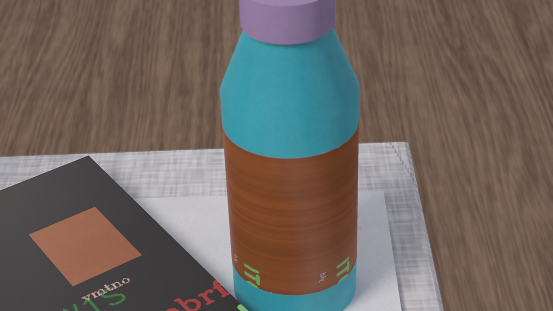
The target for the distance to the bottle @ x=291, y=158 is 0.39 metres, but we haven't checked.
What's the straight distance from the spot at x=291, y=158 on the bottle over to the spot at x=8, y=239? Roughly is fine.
The distance is about 0.13 metres.

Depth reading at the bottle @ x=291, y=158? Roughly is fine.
Approximately 0.35 metres.

